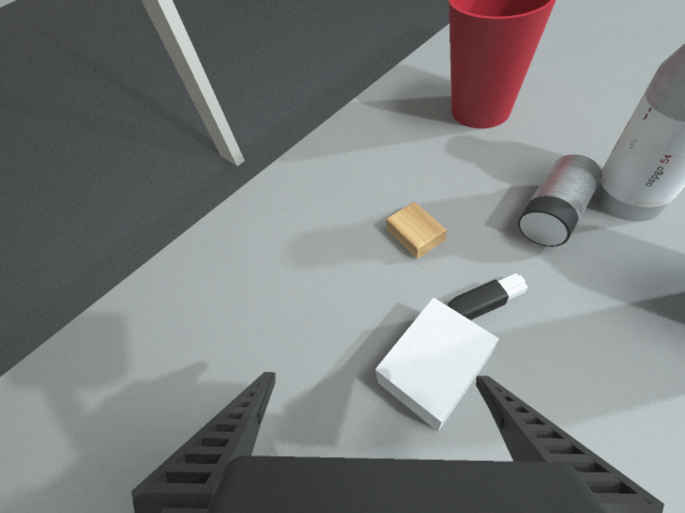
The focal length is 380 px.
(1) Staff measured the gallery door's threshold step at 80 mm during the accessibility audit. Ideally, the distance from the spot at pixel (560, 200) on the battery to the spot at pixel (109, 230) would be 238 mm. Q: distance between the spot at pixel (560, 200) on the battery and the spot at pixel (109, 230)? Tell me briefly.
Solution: It comes to 1608 mm.
